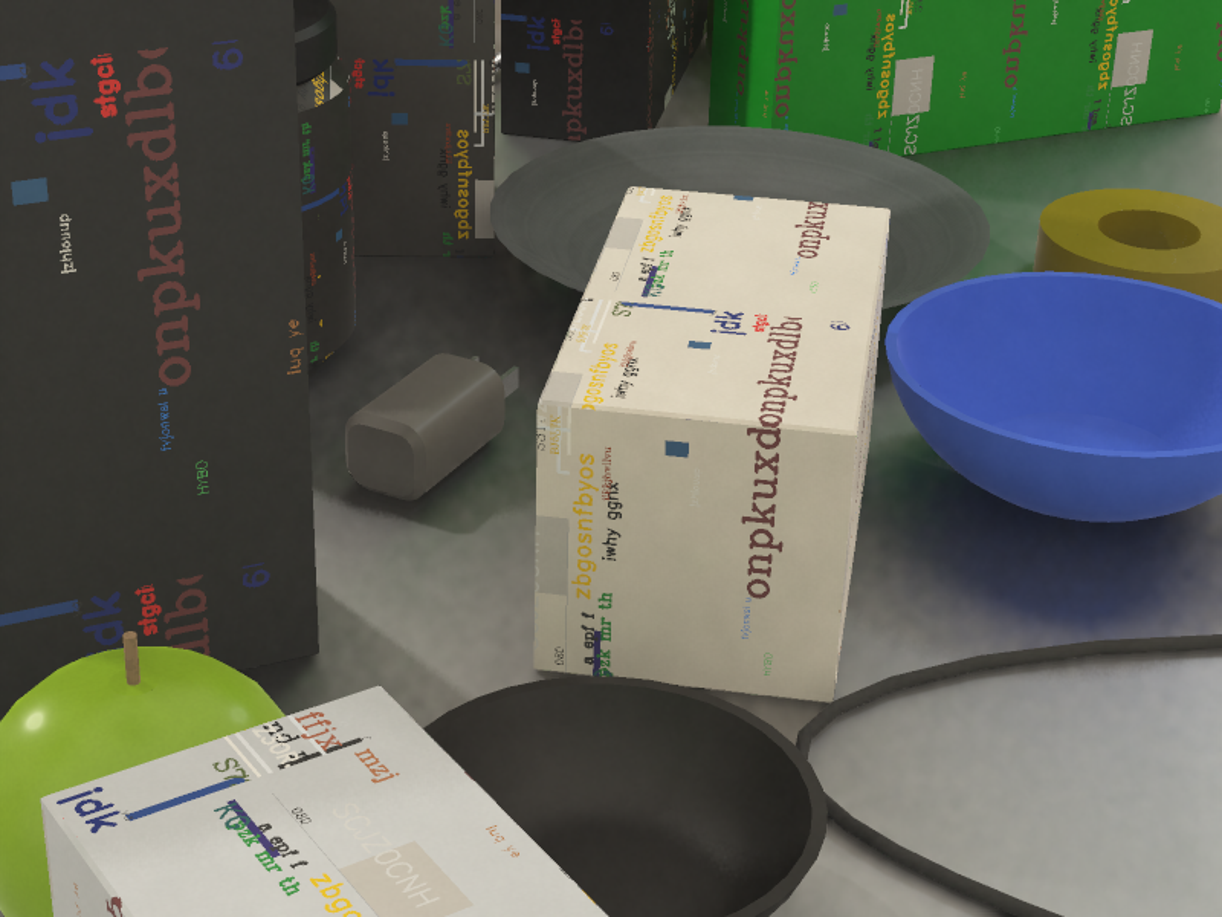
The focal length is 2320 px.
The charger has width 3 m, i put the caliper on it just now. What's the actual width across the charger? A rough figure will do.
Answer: That 3 m doesn't fit this picture. I'd estimate 3 cm.
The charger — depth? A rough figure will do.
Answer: 60 cm.
